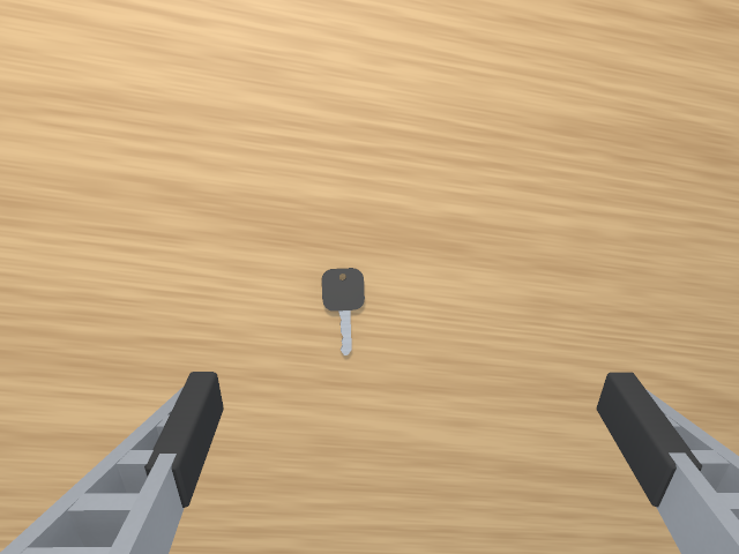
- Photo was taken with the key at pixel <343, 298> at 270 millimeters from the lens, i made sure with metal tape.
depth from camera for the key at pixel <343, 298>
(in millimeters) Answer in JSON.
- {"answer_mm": 270}
